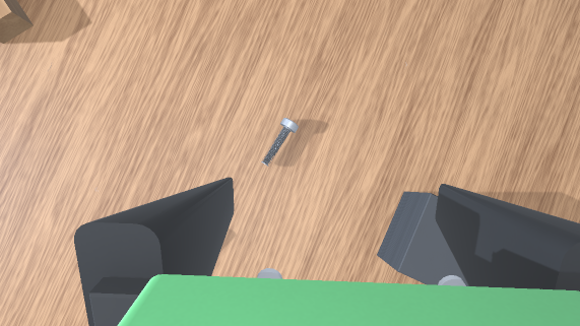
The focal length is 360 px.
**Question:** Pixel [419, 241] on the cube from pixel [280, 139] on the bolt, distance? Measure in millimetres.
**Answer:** 135 mm

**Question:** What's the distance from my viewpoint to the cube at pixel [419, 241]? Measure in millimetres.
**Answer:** 254 mm

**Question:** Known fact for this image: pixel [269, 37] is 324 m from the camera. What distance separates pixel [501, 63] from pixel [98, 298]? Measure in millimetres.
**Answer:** 362 mm

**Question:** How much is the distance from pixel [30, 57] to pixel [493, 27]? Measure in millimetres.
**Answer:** 416 mm

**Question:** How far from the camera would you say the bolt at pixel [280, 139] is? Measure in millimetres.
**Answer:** 307 mm

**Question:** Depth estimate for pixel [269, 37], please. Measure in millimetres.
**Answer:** 324 m can't be right. It looks like about 324 mm.

